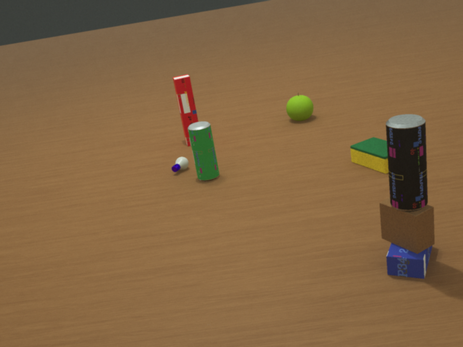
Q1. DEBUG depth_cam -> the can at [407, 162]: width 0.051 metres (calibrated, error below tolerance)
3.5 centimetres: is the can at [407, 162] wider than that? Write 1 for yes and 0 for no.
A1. 1

